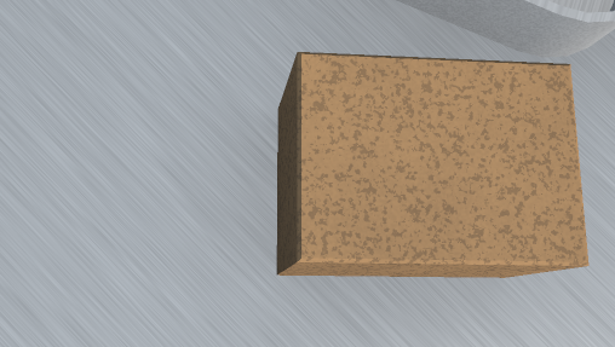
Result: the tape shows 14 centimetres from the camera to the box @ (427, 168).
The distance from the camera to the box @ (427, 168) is 14 centimetres.
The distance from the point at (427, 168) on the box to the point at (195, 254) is 6.4 centimetres.
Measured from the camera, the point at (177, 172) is 17.5 centimetres away.
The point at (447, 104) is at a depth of 14.3 centimetres.
